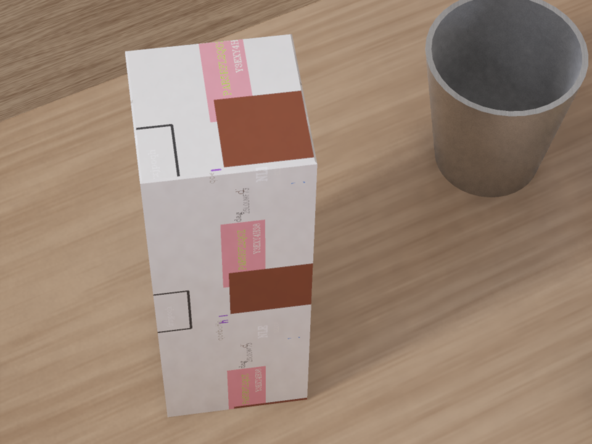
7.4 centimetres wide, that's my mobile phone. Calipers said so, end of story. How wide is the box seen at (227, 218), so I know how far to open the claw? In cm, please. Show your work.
Distance ≈ 60.6 cm
Edge pixels: (146, 234), (315, 214)
Size in pixels = √((315 - 146)² + (234 - 214)²) = 170 px
Focal length ≈ 1550 px
Real size = distance × size in pixels / focal length = 60.6 × 170 / 1550 = 6.6 cm
